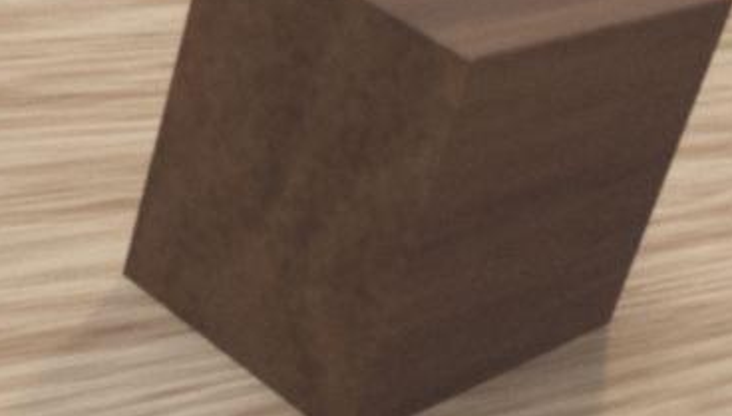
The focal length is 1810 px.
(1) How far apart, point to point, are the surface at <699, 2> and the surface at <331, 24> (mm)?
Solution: 70 mm
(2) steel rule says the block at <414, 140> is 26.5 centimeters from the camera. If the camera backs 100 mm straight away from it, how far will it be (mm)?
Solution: 365 mm
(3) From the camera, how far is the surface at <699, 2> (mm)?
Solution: 304 mm
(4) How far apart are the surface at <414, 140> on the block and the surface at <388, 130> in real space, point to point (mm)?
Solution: 5 mm
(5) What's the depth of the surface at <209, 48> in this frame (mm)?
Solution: 288 mm
